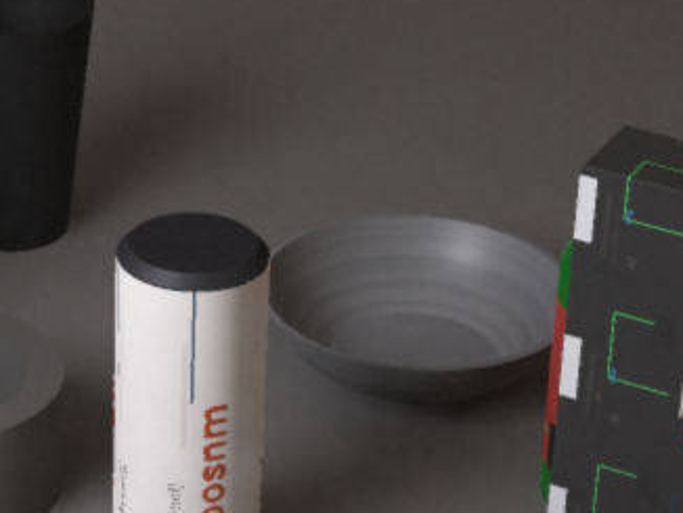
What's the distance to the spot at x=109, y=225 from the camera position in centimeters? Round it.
About 134 cm.
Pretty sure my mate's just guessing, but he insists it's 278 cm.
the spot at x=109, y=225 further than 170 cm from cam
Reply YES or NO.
NO.
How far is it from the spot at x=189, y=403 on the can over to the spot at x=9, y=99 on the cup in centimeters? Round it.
About 27 cm.
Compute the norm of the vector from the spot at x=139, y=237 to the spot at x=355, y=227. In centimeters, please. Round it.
About 24 cm.
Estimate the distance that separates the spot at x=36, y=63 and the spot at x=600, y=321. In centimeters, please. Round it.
About 32 cm.
